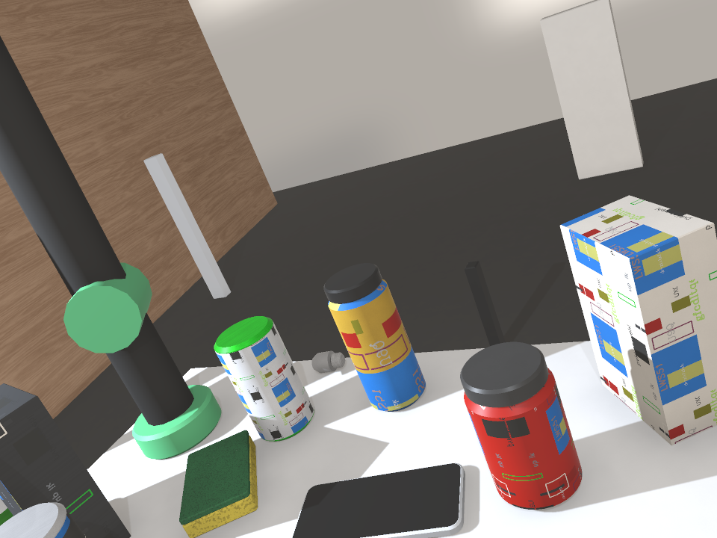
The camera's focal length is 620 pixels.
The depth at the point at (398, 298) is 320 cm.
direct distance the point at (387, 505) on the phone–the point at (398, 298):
264.4 cm
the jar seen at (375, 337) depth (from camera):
66.2 cm
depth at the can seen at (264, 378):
70.1 cm
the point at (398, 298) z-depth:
320 cm
